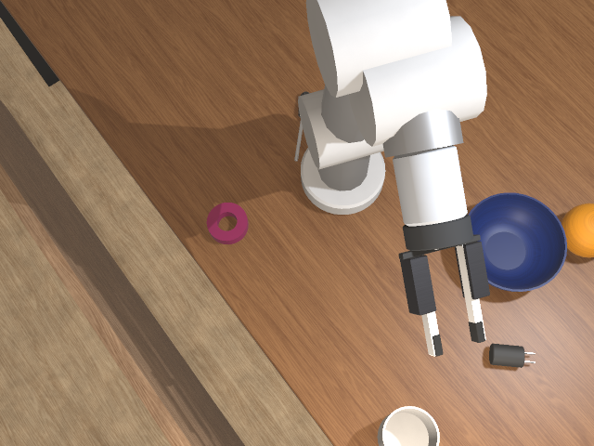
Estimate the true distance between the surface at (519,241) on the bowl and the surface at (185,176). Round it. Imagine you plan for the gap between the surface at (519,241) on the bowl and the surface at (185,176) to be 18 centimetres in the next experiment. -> About 55 centimetres.
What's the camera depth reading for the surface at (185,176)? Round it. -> 114 centimetres.
